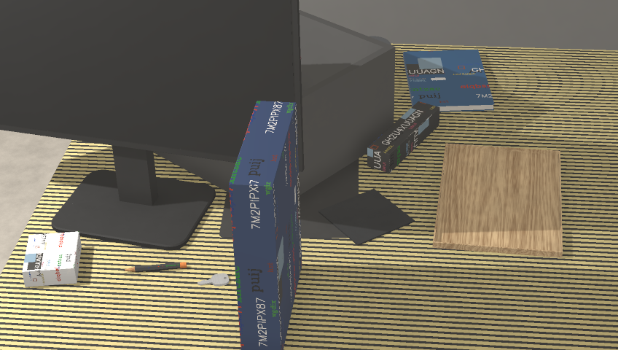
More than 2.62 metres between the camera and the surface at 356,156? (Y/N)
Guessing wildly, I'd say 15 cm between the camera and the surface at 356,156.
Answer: N.
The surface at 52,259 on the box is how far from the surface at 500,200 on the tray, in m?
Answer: 0.68 metres.
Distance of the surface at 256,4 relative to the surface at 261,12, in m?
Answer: 0.01 metres.
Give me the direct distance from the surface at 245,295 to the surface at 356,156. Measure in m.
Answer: 0.51 metres.
